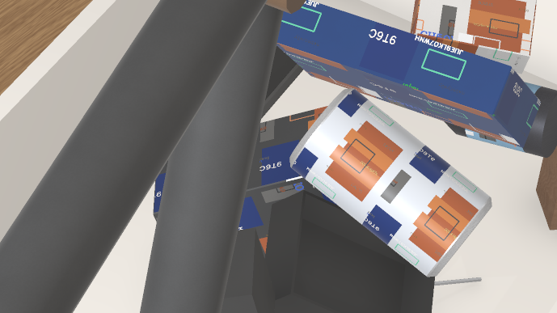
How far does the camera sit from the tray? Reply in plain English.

The camera is 178 centimetres from the tray.

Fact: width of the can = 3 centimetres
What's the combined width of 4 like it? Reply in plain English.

It works out to 12 centimetres.

